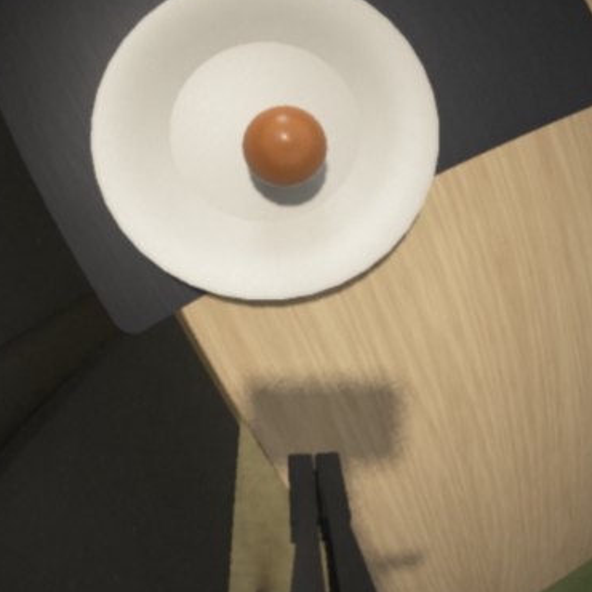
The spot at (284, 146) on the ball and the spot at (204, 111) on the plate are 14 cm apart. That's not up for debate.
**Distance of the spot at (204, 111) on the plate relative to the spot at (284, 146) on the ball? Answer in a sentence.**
I get 14 cm.

